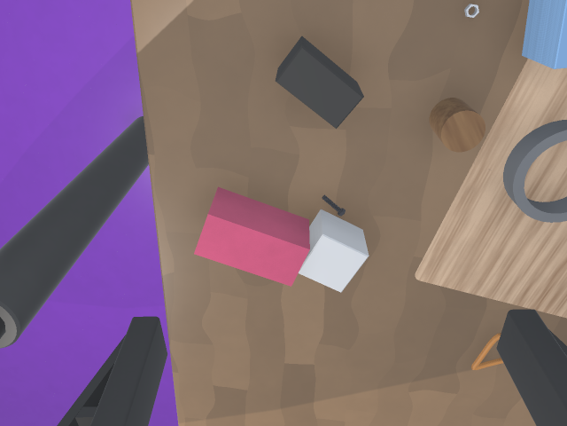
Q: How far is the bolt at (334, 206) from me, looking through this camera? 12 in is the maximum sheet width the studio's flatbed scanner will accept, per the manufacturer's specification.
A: Looks like 18.3 in.
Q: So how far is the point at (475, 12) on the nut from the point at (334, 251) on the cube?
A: Roughly 9.4 in.
